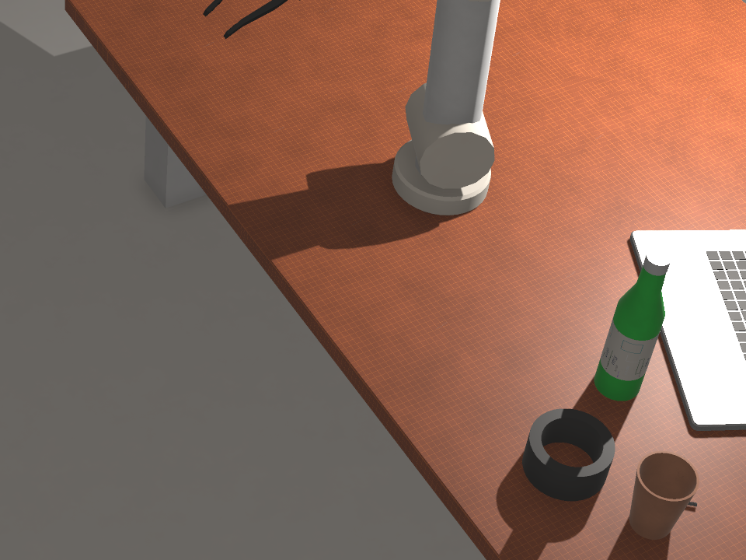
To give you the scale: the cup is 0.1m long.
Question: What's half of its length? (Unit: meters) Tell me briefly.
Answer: That would be 0.05m.

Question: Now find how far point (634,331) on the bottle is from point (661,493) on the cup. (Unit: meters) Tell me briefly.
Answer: I get 0.19m.

